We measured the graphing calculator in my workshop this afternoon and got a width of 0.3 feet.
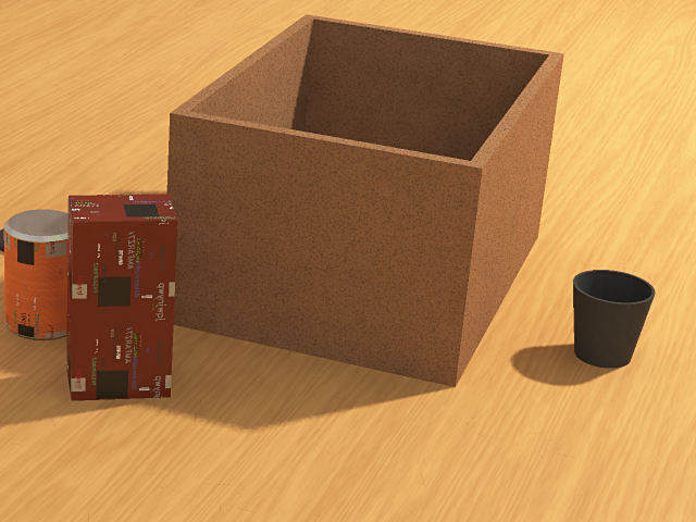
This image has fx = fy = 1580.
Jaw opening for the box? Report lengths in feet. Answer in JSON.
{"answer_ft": 0.3}
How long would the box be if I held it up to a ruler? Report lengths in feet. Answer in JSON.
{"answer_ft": 0.6}
